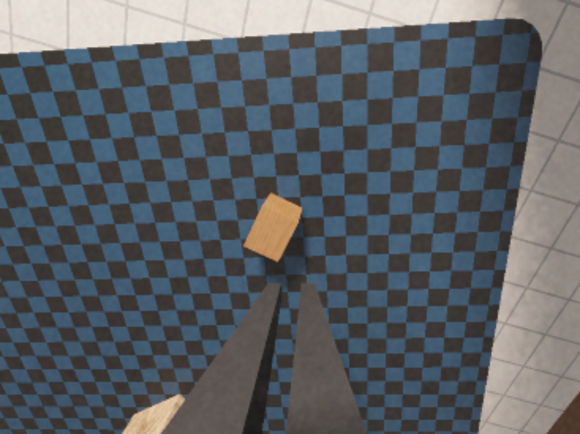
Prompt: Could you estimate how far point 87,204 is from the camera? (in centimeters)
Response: 17 centimetres.

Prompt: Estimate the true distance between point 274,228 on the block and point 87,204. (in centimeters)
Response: 10.7 centimetres.

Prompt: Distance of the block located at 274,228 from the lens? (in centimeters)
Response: 13.8 centimetres.

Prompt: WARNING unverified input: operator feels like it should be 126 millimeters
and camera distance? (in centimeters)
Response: 13.8 centimetres.

